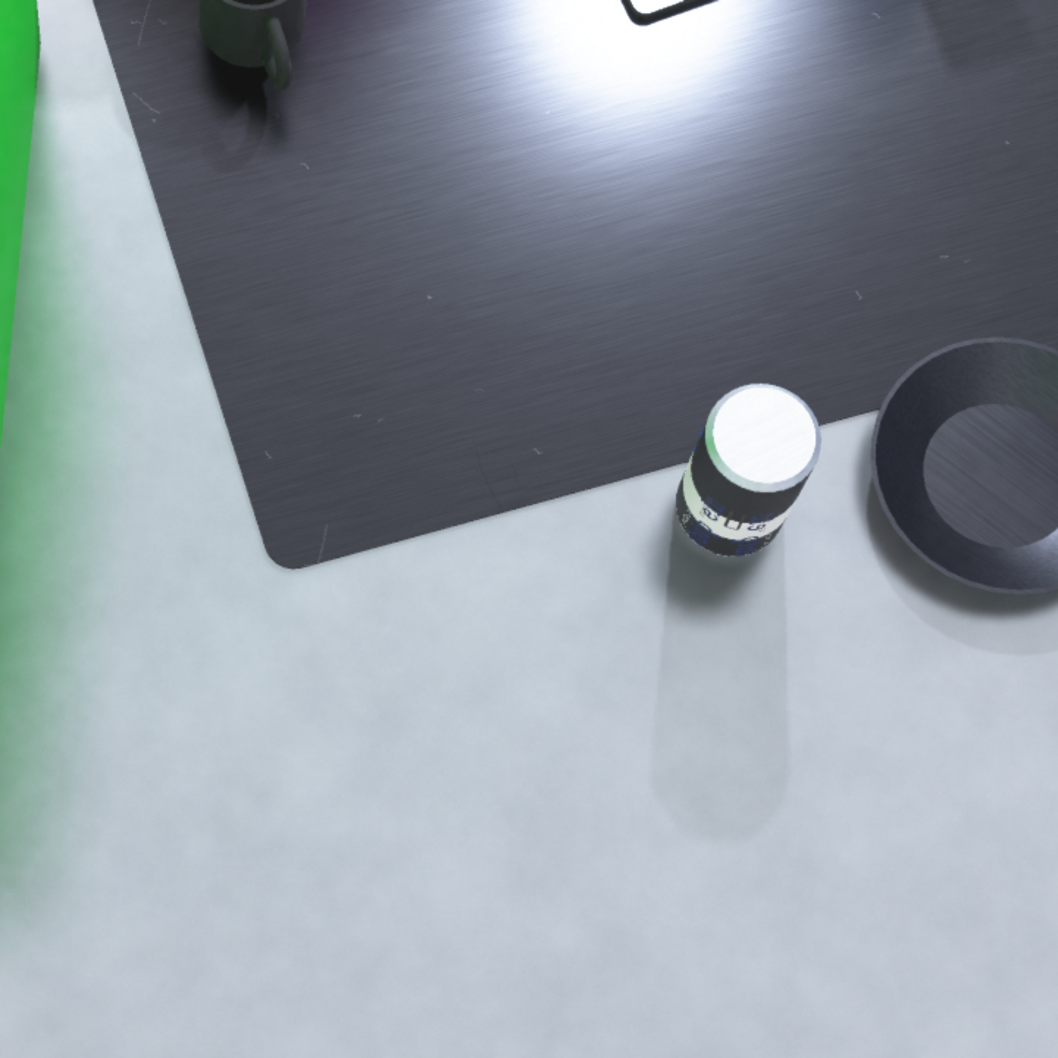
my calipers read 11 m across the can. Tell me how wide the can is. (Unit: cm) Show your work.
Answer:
11 m can't be right, so I'll go by the picture.
Depth ≈ 177.5 cm
Edge pixels: (697, 445), (797, 495)
Apparent span = √((797 − 697)² + (495 − 445)²) = 112 px
Focal length ≈ 3120 px
Actual span = depth × apparent span ÷ focal length = 177.5 × 112 ÷ 3120 = 6.4 cm
